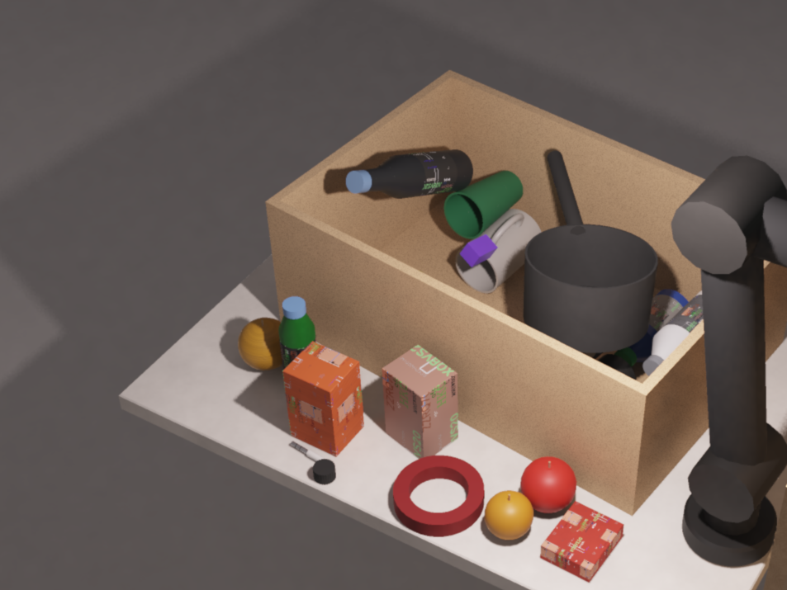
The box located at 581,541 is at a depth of 1.79 metres.
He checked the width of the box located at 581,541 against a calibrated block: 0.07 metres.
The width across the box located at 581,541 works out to 0.07 metres.
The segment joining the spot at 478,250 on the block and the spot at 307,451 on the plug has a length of 0.35 metres.
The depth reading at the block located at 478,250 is 1.92 metres.
